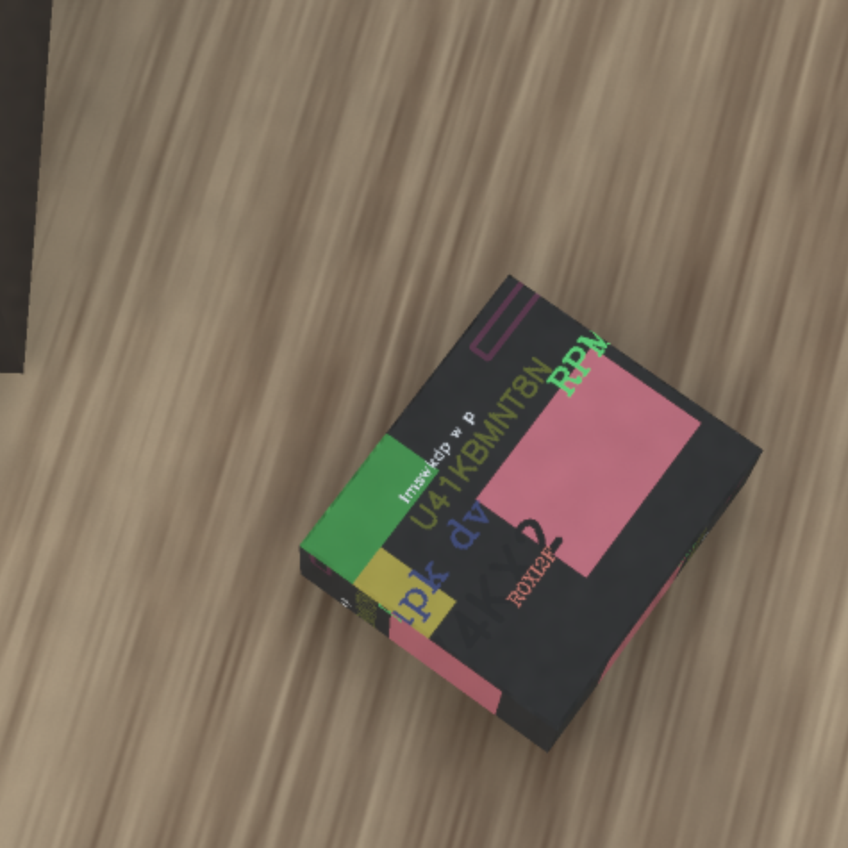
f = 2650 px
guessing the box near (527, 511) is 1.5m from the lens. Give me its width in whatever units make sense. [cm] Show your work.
Depth ≈ 59.8 cm
Endpoints: (400, 416), (655, 602)
Size in the image = sqrt((655 - 400)^2 + (602 - 416)^2) = 316 px
Physical size = depth * size in the image / focal length = 59.8 * 316 / 2650 = 7.1 cm
